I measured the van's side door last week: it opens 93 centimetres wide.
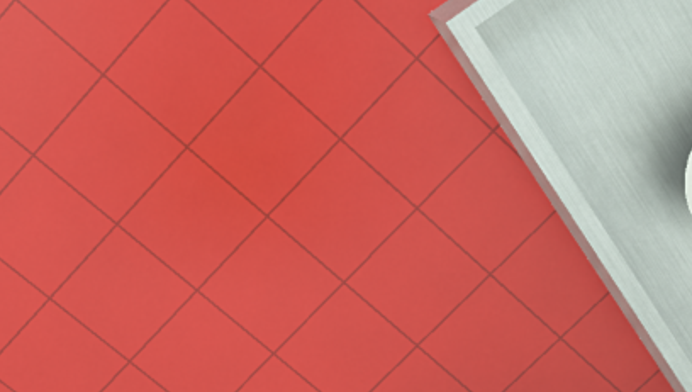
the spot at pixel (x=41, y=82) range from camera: 22.1 centimetres.
